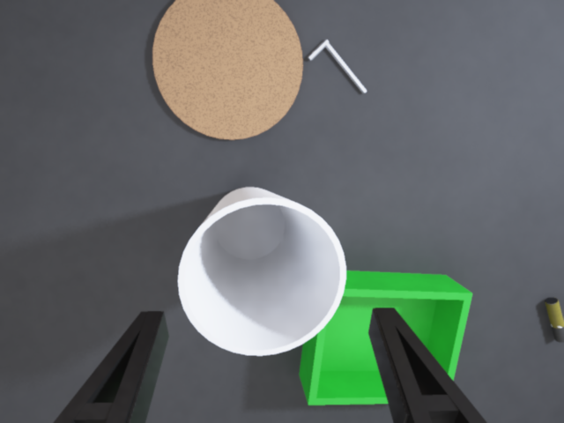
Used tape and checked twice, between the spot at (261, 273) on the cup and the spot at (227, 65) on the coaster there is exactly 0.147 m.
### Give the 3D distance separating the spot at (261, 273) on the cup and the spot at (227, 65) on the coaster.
0.147 m

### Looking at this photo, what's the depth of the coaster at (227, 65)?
0.265 m

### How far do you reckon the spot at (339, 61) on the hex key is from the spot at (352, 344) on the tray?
0.229 m

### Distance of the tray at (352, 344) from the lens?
0.331 m

